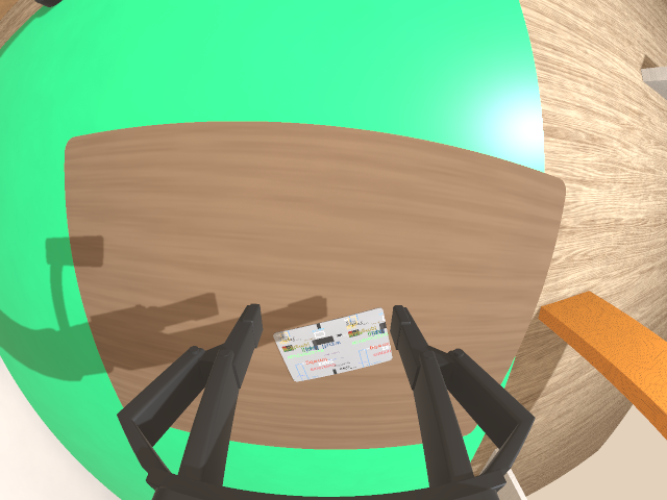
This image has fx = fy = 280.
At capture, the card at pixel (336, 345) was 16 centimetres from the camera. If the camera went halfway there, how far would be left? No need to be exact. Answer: 8 centimetres
